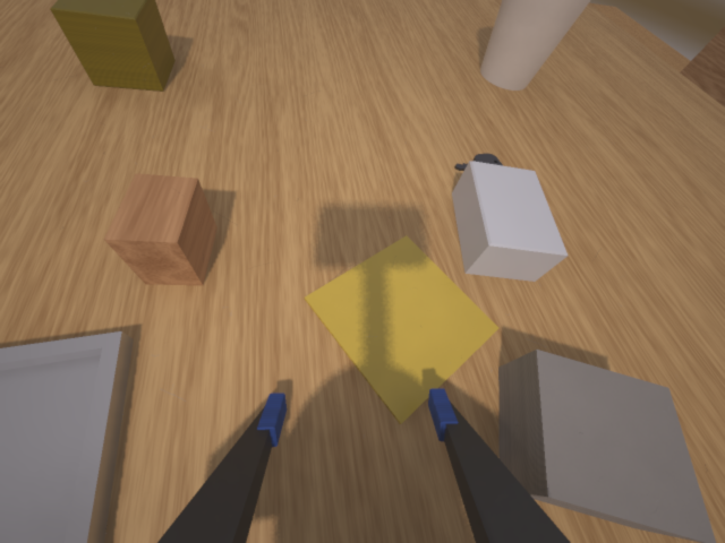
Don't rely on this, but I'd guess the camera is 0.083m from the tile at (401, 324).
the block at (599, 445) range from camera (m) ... 0.13
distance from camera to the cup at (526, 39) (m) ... 0.319
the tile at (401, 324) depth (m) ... 0.181
